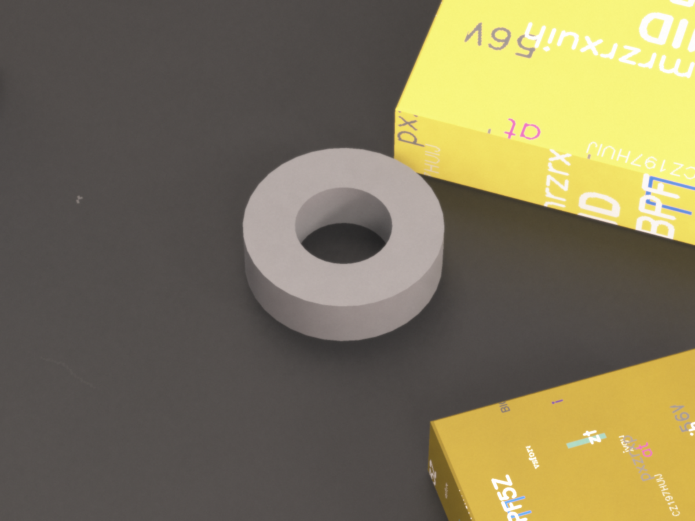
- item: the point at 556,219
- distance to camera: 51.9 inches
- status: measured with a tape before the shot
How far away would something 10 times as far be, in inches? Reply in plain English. Going by the figure you gave, it's 519 inches.
